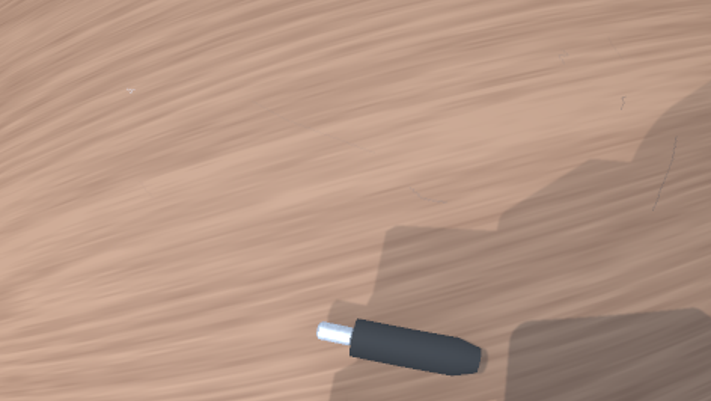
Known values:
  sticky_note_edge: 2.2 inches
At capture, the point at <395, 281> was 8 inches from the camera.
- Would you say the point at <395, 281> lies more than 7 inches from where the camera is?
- yes
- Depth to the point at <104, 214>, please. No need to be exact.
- around 9 inches
